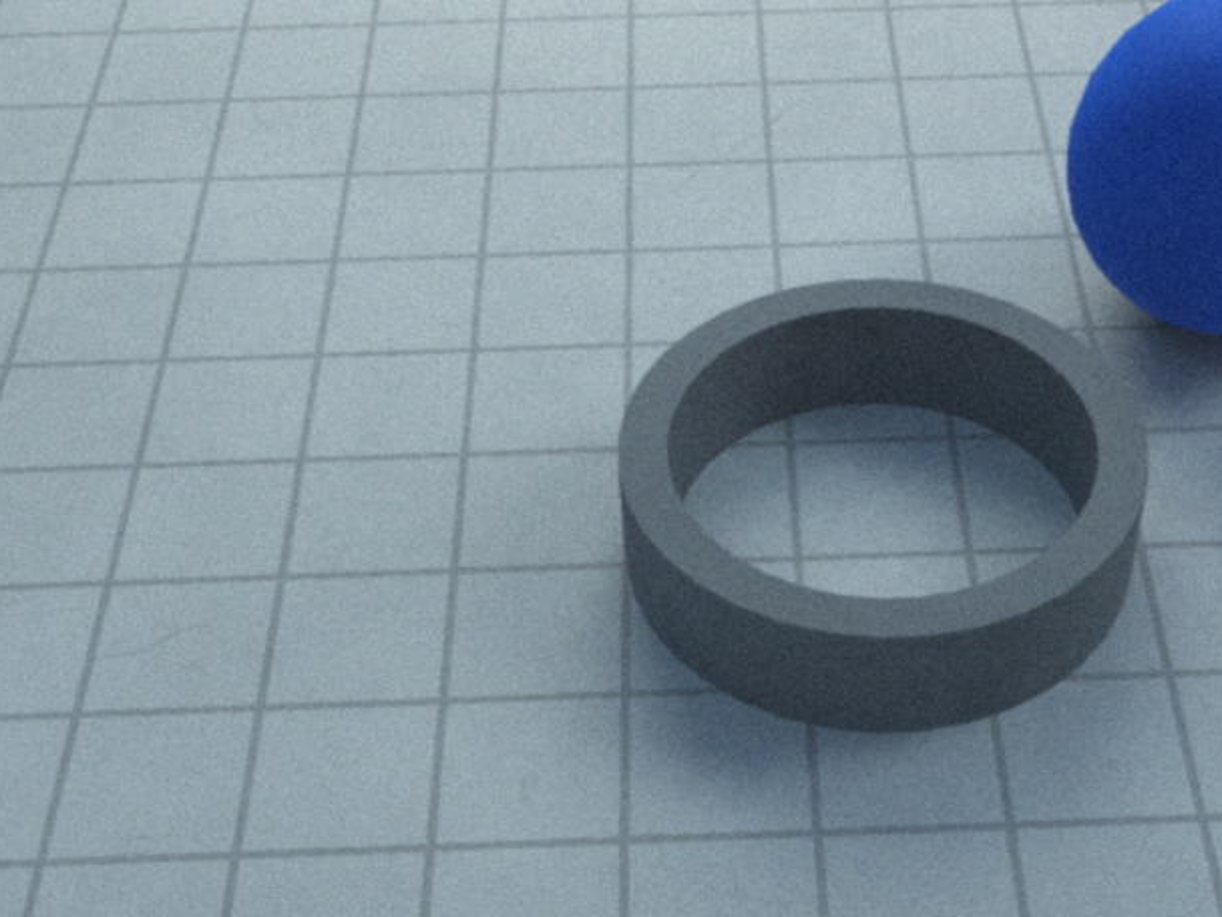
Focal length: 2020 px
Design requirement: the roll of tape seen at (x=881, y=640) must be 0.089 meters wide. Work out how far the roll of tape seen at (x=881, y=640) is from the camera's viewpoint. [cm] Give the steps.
Actual size ≈ 8.9 cm
Edge pixels: (620, 481), (1139, 529)
Size in the image = √((1139 − 620)² + (529 − 481)²) = 521 px
Distance from the camera = focal length × actual size ÷ size in the image = 2020 × 8.9 ÷ 521 = 34.5 cm
